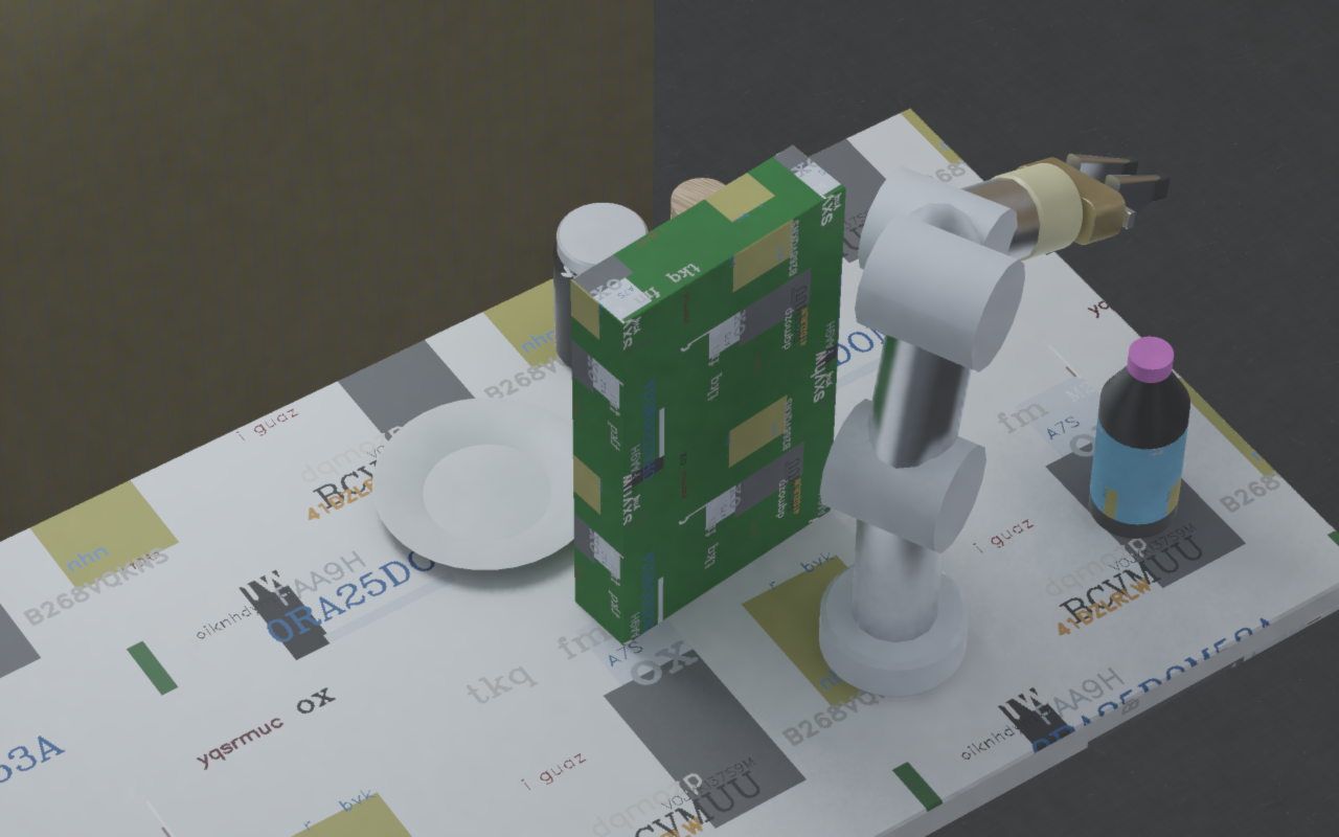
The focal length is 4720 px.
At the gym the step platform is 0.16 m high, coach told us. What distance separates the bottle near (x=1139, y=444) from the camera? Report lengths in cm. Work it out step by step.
Physical size ≈ 6.0 cm
Edges: (1096, 432), (1185, 442)
Size in pixels = √((1185 − 1096)² + (442 − 432)²) = 90 px
Distance = focal length × physical size ÷ size in pixels = 4720 × 6.0 ÷ 90 = 314.7 cm
